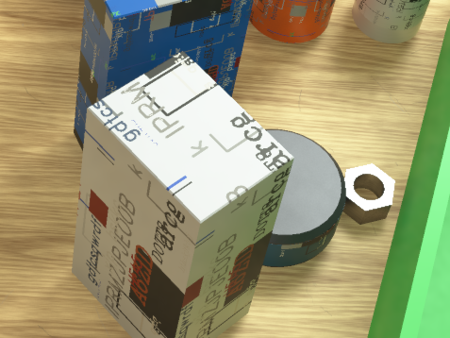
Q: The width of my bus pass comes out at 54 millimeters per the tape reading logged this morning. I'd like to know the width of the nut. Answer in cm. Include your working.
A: Distance from the camera ≈ 87.6 cm
Edges: (346, 193), (393, 195)
Apparent size = √((393 - 346)² + (195 - 193)²) = 47 px
Focal length ≈ 1380 px
True size = distance from the camera × apparent size / focal length = 87.6 × 47 / 1380 = 3.0 cm
